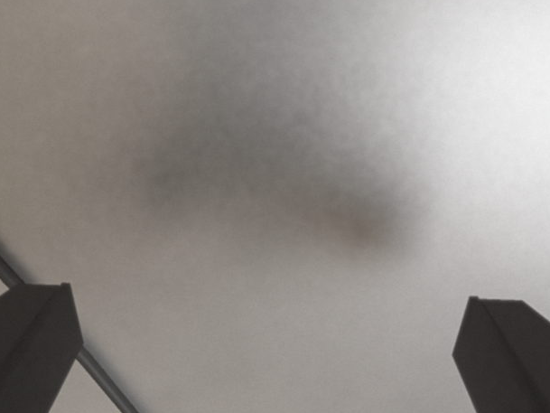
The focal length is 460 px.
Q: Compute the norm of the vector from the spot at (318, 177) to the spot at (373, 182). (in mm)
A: 12 millimetres
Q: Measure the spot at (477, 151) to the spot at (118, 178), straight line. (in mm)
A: 78 millimetres
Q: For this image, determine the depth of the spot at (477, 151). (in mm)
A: 98 millimetres
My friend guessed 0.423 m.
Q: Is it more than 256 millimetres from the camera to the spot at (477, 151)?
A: no
